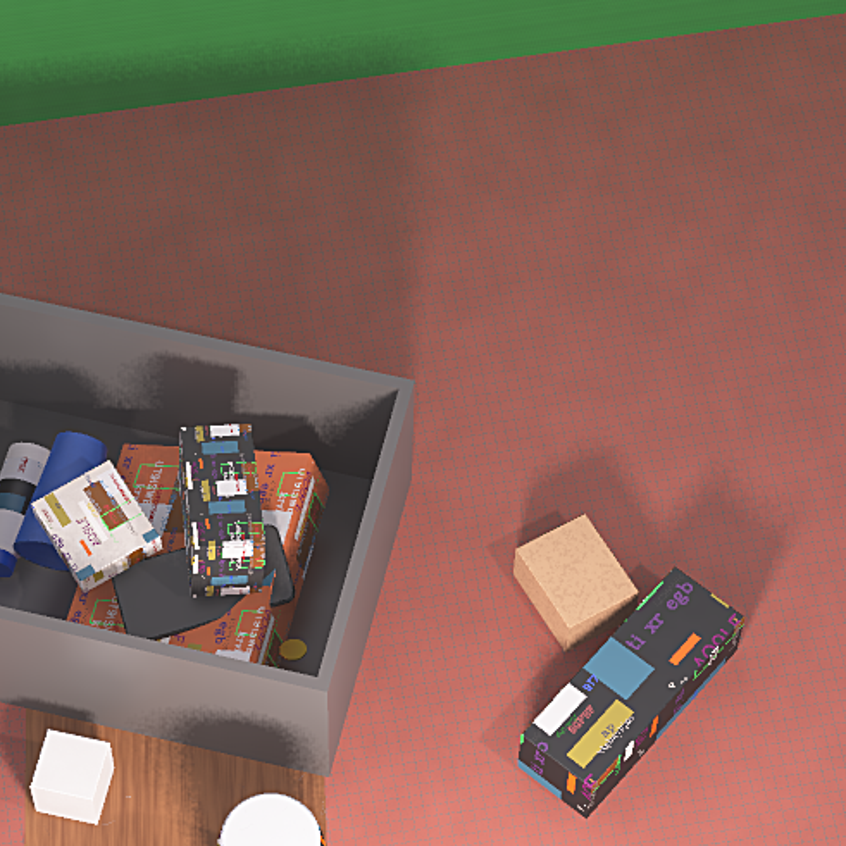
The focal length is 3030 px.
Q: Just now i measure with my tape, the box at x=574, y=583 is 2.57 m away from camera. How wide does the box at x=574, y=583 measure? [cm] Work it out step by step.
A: Distance from the camera ≈ 257.0 cm, as given
Edges: (536, 608), (612, 557)
Size in pixels = √((612 − 536)² + (608 − 557)²) = 92 px
Real size = distance from the camera × size in pixels / focal length = 257.0 × 92 / 3030 = 7.8 cm
